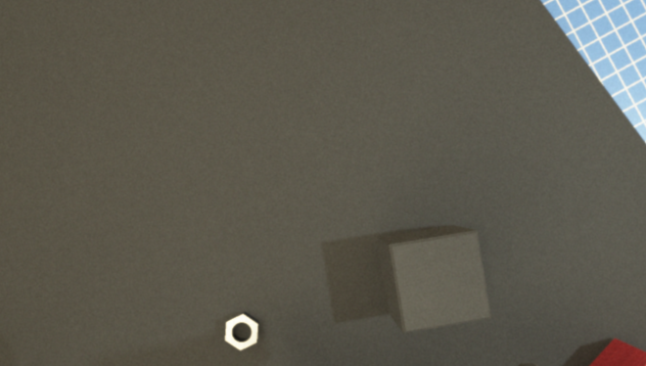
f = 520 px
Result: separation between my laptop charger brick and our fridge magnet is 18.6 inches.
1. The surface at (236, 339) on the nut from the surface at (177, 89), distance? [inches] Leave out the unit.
4.3
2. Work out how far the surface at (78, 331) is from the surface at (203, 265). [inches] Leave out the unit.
2.3
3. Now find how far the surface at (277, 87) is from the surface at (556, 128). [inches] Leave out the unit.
4.8
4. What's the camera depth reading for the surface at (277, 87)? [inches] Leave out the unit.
8.9
